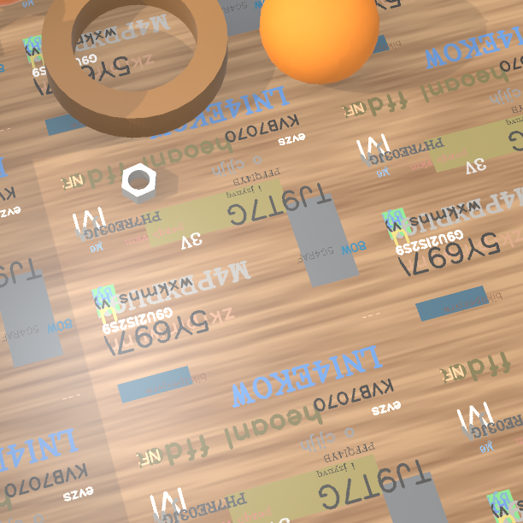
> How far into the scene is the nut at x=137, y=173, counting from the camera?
About 96.9 centimetres
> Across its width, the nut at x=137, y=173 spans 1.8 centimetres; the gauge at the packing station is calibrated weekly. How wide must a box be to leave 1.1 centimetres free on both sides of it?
4 centimetres
